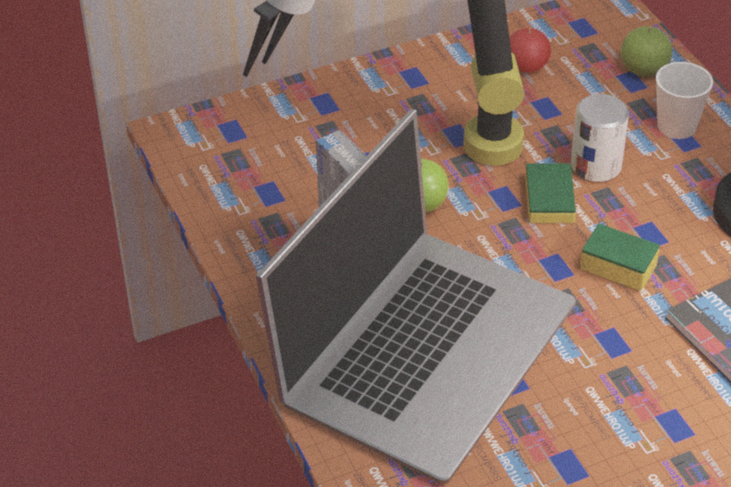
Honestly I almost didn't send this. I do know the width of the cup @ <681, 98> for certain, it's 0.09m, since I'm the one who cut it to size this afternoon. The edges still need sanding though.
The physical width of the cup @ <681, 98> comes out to 0.09m.
